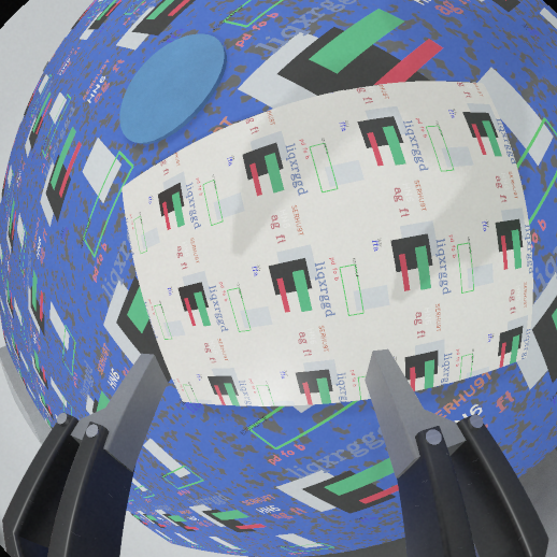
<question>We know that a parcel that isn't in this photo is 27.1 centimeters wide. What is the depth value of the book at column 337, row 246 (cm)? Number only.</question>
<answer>10.4</answer>
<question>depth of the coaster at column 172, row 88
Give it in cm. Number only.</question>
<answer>11.8</answer>
